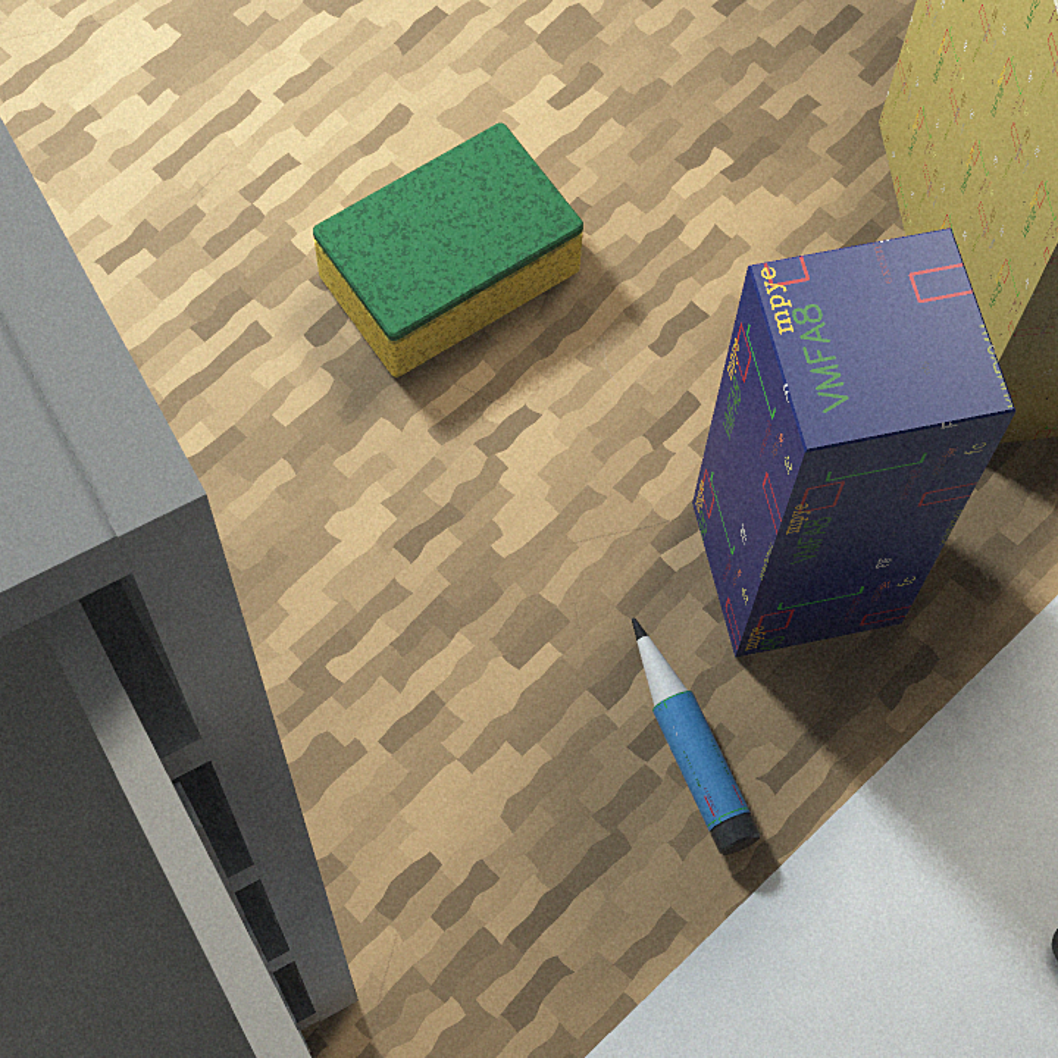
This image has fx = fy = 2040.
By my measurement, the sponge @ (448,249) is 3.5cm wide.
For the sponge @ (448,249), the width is 3.5cm.
